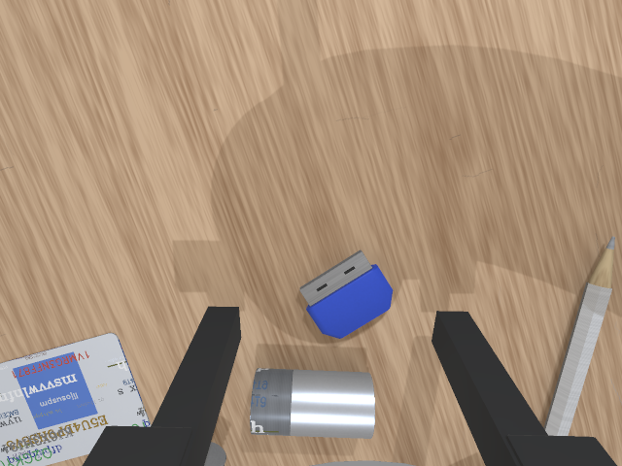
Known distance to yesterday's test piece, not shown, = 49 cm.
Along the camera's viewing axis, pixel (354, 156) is 16 cm out.
